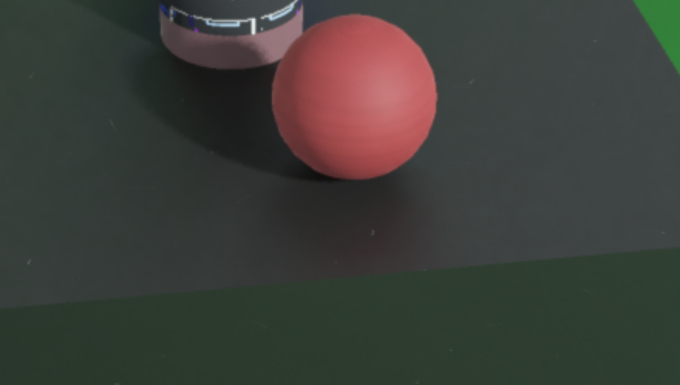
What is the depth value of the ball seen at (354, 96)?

47.8 cm

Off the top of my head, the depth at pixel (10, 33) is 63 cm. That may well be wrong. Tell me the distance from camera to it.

59 cm

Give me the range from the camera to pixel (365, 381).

50.3 cm

